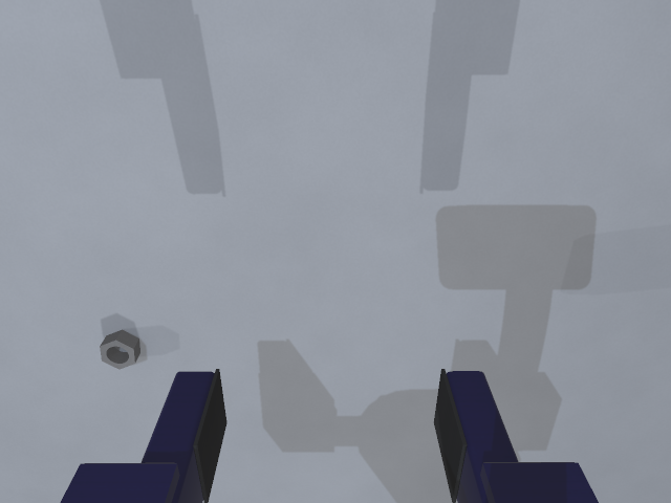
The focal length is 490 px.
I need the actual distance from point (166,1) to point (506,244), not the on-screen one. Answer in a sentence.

The Euclidean distance from point (166,1) to point (506,244) measures 0.136 m.

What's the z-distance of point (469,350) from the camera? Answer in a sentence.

Relative to the camera, point (469,350) sits at a depth of 0.202 m.

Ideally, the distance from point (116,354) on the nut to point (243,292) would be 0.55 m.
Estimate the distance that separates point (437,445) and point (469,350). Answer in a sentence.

A string stretched from point (437,445) to point (469,350) would measure 0.057 m.

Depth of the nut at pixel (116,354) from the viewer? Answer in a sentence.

Along the camera's viewing axis, the nut at pixel (116,354) is 0.197 m out.

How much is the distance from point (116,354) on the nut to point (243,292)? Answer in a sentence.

Between point (116,354) on the nut and point (243,292), the distance is 0.059 m.

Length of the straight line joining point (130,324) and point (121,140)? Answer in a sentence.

A straight line from point (130,324) to point (121,140) would be 0.074 m long.

